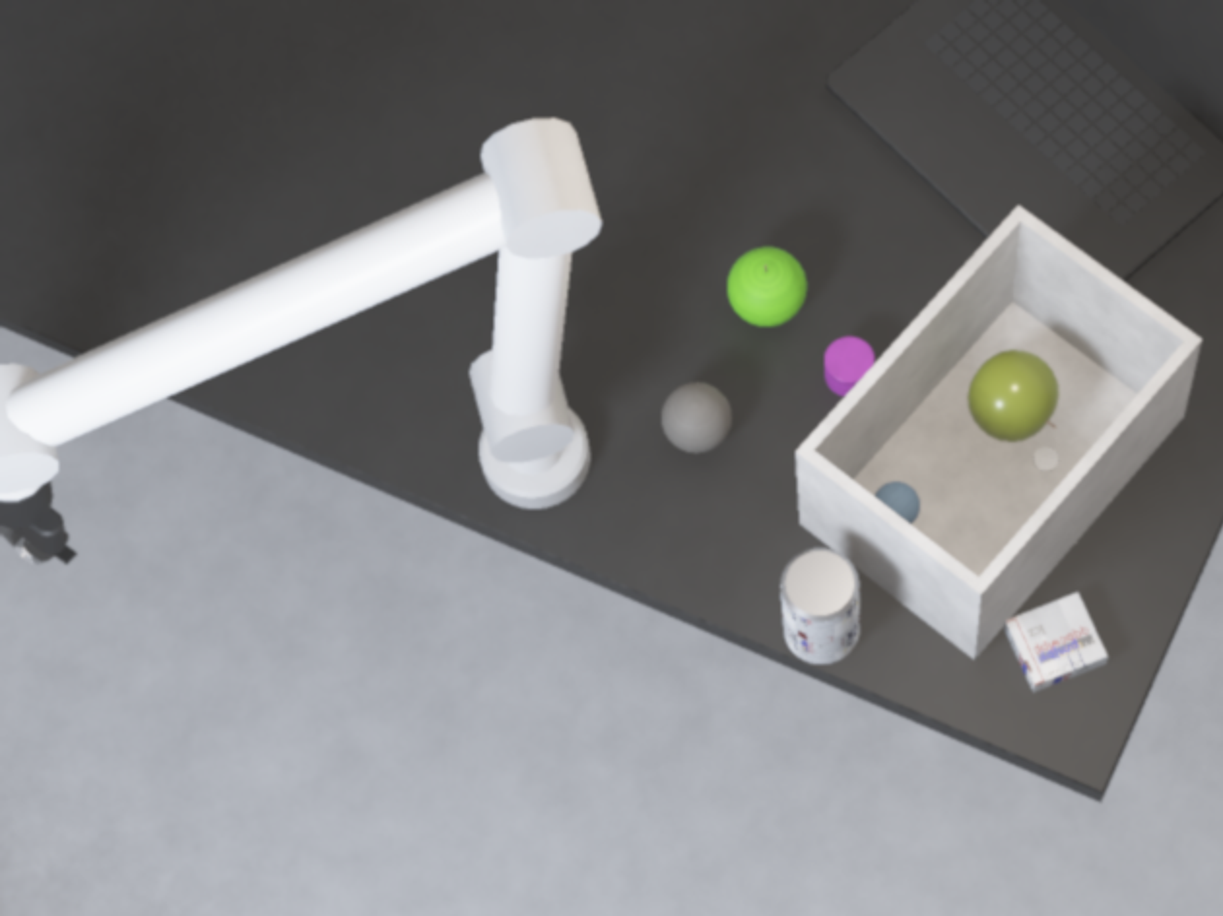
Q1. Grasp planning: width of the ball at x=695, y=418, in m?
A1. 0.06

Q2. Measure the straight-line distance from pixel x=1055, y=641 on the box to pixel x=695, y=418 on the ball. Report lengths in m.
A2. 0.37

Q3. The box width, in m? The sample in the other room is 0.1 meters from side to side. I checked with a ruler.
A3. 0.07

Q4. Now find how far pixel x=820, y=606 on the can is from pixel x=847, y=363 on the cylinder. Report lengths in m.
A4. 0.28

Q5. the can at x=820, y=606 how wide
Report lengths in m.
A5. 0.06

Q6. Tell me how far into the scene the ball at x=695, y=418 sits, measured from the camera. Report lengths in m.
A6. 2.85

